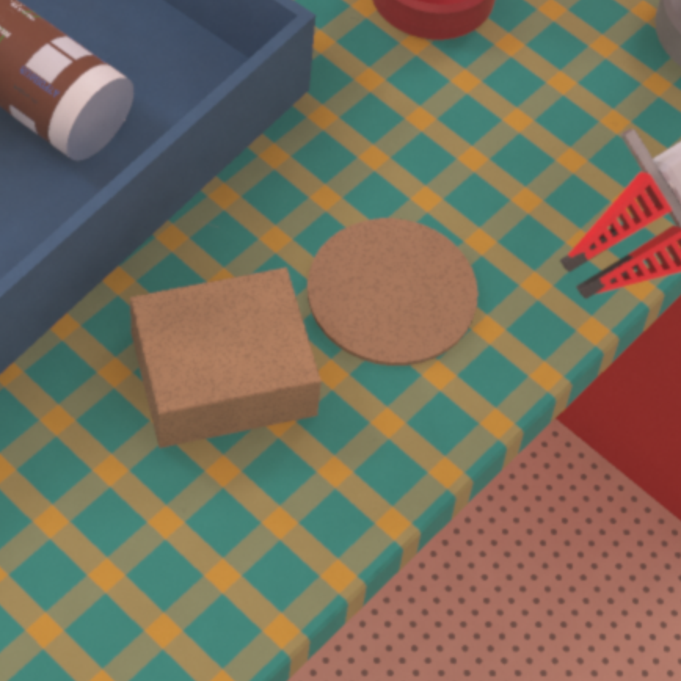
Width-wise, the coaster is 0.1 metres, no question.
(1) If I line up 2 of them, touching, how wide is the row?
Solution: 0.2 metres.
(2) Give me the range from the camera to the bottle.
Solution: Approximately 1.27 metres.
